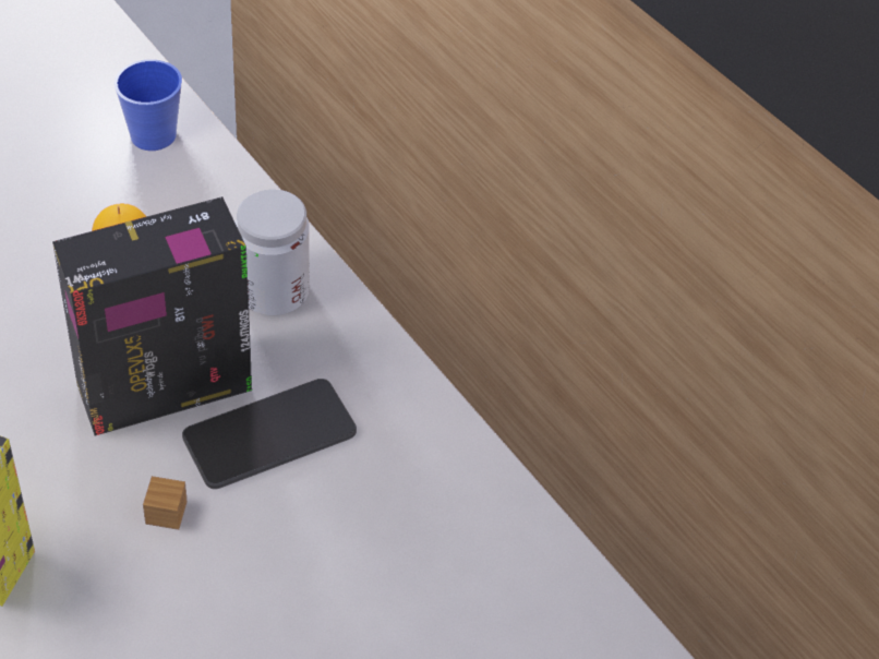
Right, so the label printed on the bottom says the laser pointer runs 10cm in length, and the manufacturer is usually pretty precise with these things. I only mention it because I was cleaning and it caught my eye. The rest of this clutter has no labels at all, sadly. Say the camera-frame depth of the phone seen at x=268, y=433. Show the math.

True size: about 15.1 cm
Edge pixels: (193, 461), (343, 404)
Apparent size = sqrt((343 - 193)^2 + (461 - 404)^2) = 160 px
Focal length: about 1600 px
Depth = focal length * true size / apparent size = 1600 * 15.1 / 160 = 151.0 cm
